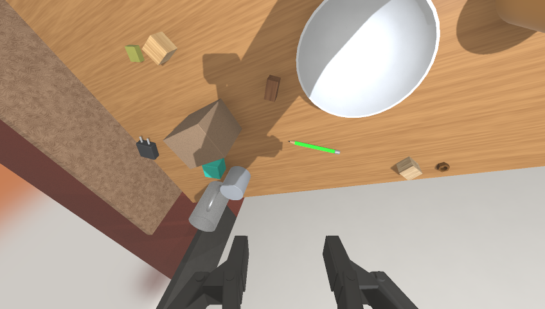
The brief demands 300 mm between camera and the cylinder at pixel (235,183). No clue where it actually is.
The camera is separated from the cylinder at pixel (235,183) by 474 mm.
